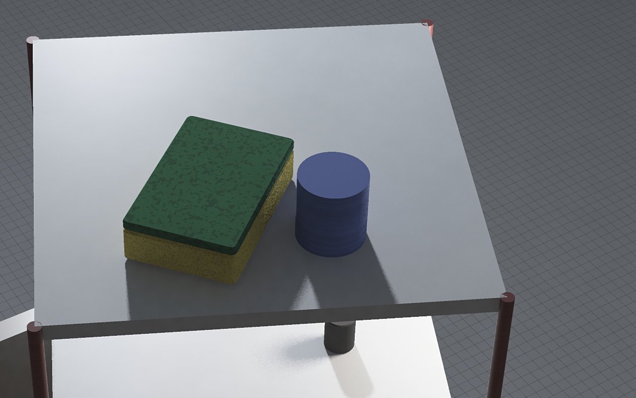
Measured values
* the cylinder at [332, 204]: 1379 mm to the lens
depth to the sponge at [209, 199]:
1402 mm
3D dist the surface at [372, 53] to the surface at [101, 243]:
344 mm
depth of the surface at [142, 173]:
1485 mm
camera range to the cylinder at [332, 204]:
1379 mm
